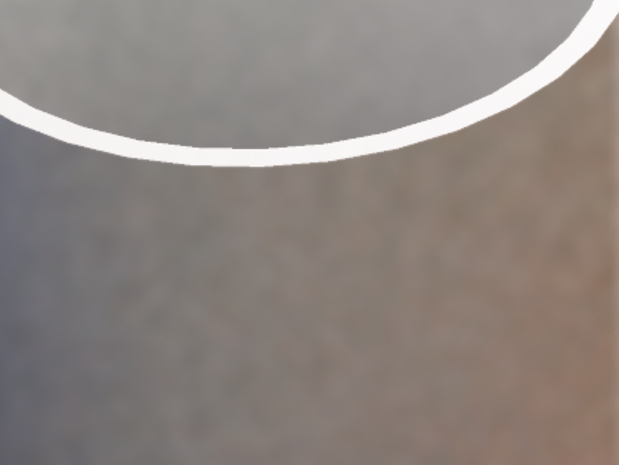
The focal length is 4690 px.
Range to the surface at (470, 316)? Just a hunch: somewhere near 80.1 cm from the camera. 48.5 cm
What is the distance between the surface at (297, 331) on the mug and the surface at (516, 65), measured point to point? 6.9 cm
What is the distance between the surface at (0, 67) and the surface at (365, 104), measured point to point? 4.8 cm
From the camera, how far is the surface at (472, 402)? 49.2 cm
